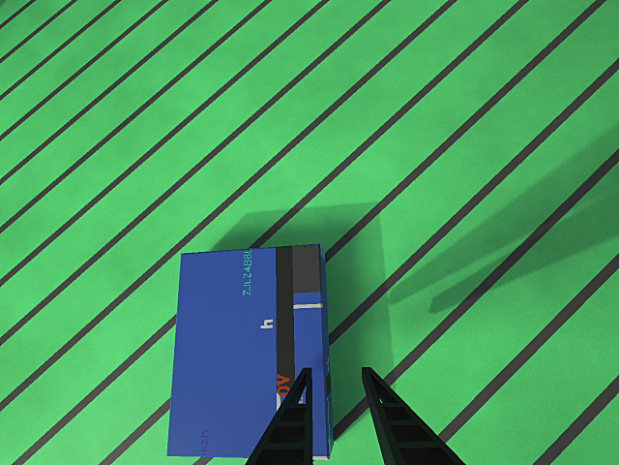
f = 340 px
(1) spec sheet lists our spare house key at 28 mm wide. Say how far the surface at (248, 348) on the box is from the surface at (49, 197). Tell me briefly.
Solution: ~168 mm
